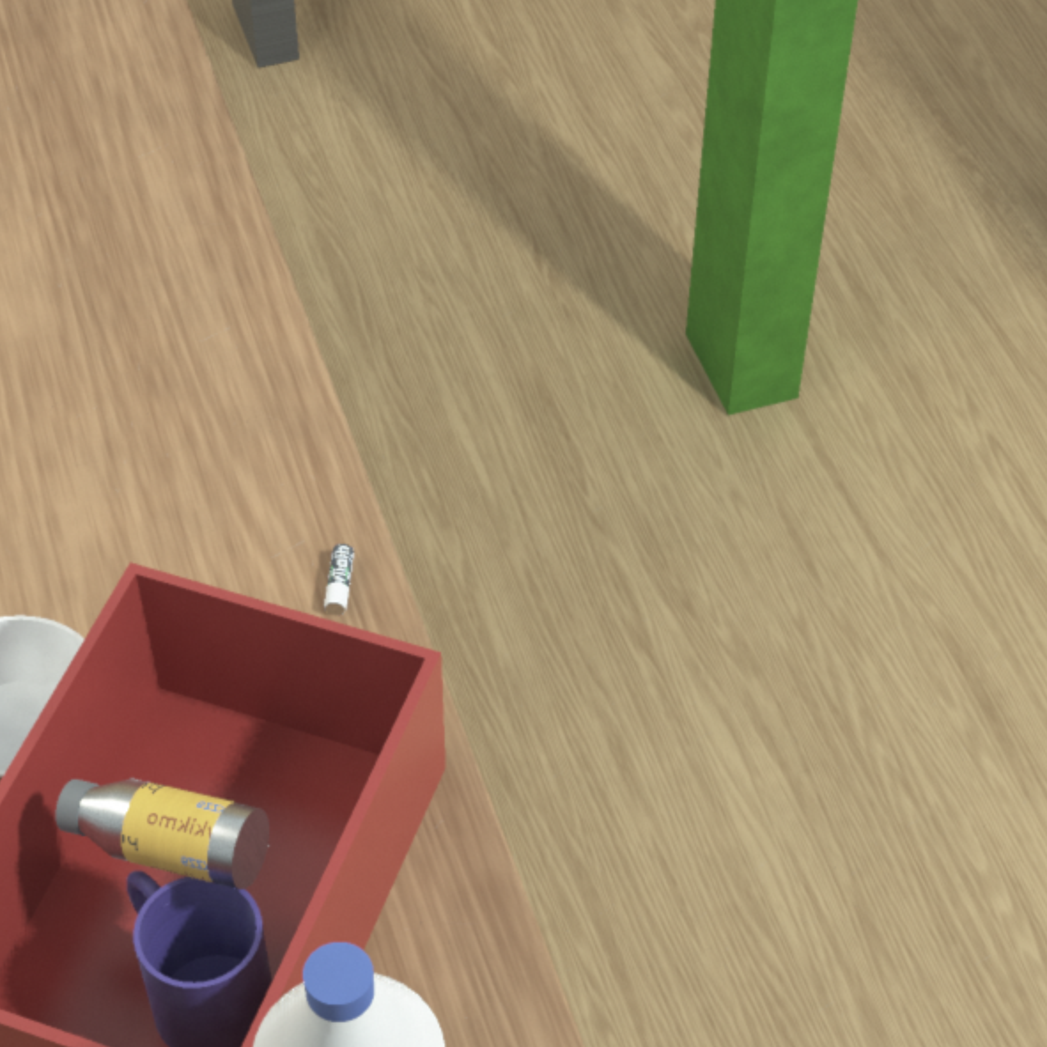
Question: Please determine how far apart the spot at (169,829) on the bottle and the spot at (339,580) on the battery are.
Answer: About 0.3 m

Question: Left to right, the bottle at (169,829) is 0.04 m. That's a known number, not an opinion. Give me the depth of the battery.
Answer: About 1.35 m

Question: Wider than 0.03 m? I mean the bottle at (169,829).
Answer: Yes

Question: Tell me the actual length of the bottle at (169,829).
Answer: About 0.11 m

